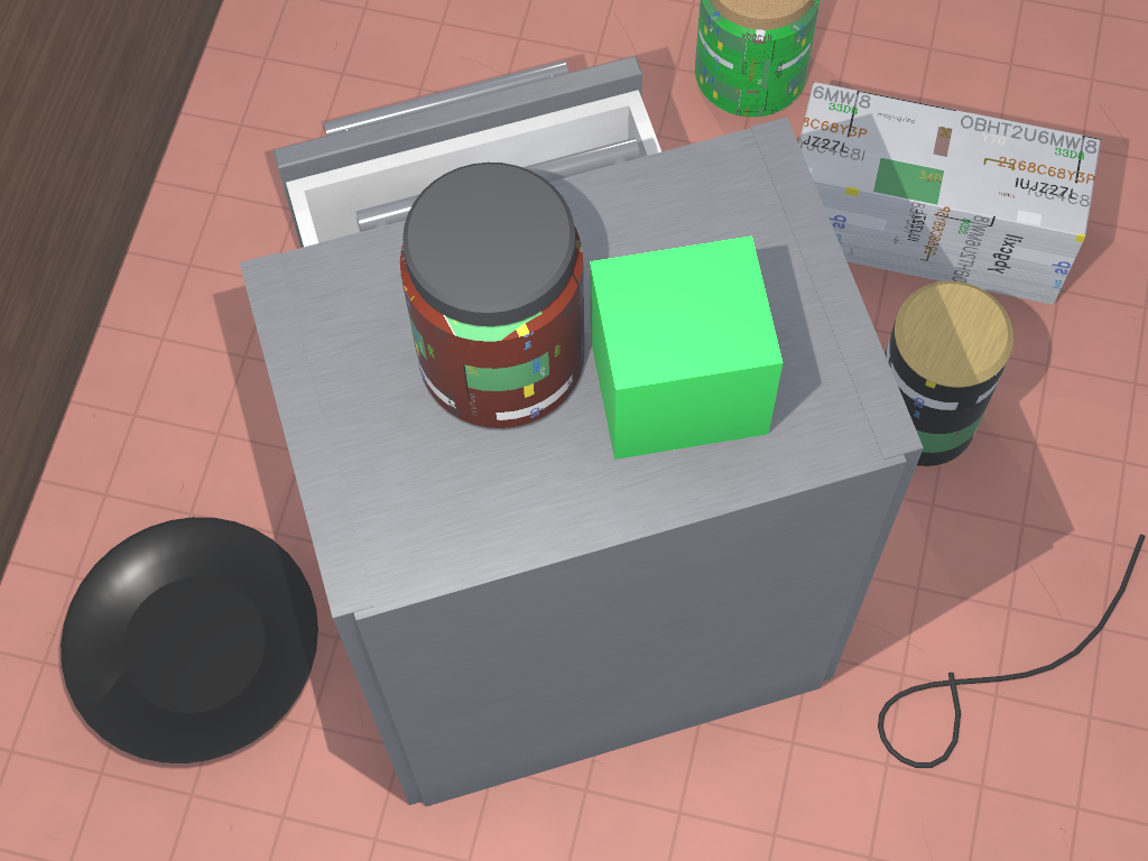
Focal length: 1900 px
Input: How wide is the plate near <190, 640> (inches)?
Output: 5.8
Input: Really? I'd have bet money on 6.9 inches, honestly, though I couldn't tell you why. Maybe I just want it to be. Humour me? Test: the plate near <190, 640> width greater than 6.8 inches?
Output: No.
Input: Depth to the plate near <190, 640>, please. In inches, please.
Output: 43.7
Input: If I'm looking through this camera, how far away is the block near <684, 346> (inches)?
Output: 29
